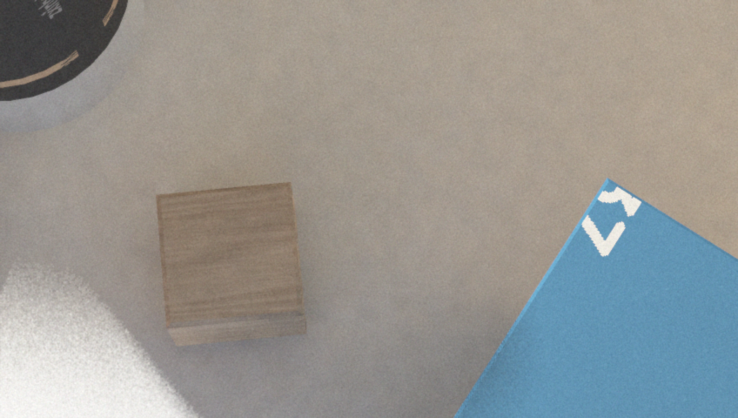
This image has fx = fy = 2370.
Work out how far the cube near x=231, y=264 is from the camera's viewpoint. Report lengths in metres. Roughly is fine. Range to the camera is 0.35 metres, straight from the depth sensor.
0.35 metres.
